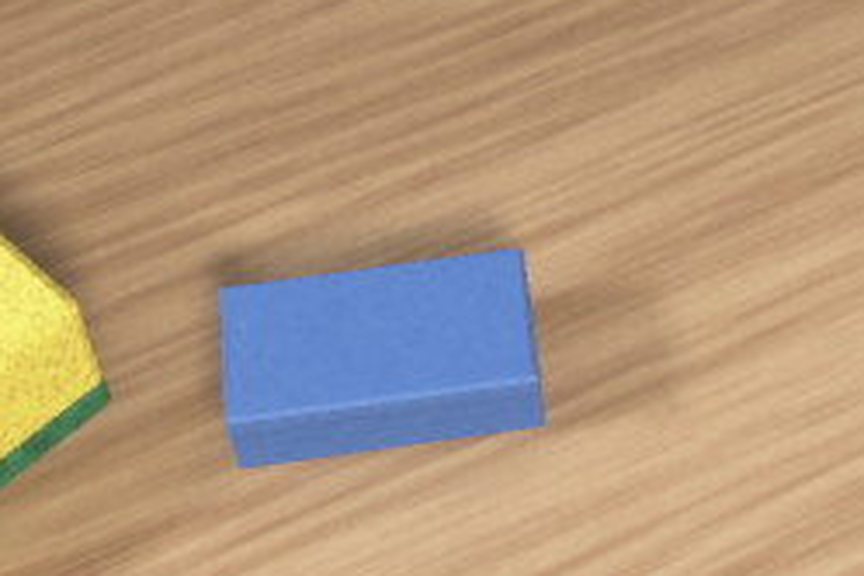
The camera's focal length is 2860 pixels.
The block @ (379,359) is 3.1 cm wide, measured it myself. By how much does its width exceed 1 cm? 2.1 cm
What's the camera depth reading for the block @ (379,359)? 47.8 cm
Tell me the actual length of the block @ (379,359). 5.2 cm
